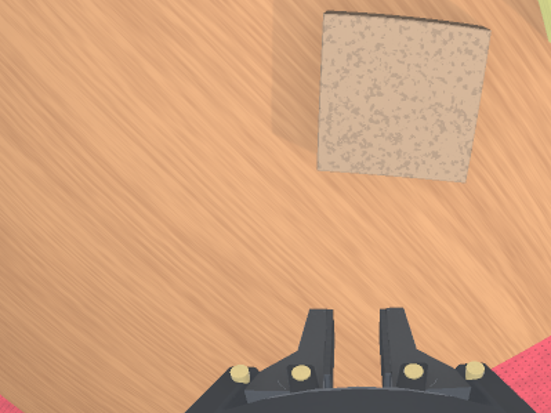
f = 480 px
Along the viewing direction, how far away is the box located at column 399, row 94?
26.2 centimetres

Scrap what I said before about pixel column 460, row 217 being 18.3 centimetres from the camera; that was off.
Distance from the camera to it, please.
31.7 centimetres

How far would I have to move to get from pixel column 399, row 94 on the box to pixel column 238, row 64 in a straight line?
10.4 centimetres

